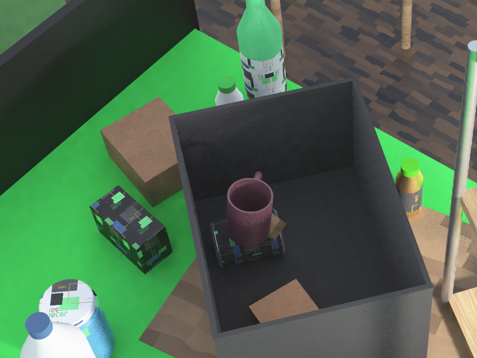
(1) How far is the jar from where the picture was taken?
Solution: Approx. 1.41 m
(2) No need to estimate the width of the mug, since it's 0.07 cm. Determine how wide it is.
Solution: It looks closer to 0.07 m, so I'd double-check that 0.07 cm.
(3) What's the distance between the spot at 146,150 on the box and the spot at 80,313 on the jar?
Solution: Approx. 0.36 m
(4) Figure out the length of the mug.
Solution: Approx. 0.1 m
